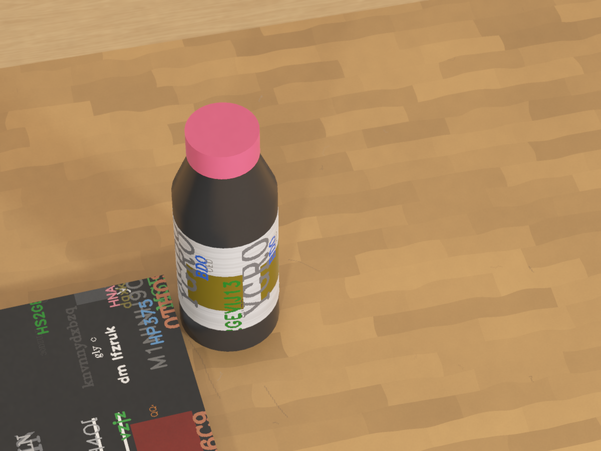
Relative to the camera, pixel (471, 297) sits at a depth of 0.925 meters.
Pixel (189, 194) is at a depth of 0.842 meters.
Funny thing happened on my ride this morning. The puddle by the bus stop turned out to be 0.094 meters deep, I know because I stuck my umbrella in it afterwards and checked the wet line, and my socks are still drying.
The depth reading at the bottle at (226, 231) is 0.844 meters.
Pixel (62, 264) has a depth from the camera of 0.937 meters.
